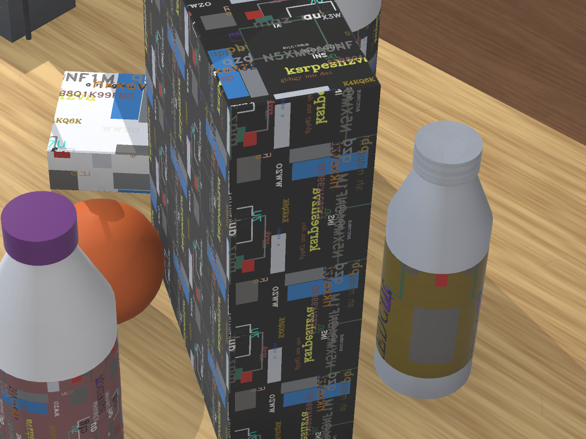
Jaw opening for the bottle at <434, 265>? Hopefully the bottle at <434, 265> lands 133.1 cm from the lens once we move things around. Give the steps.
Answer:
Distance from the camera ≈ 76.8 cm
Edge pixels: (383, 254), (486, 264)
Size in the image = sqrt((486 - 383)^2 + (264 - 254)^2) = 103 px
Focal length ≈ 1670 px
True size = distance from the camera * size in the image / focal length = 76.8 * 103 / 1670 = 4.7 cm
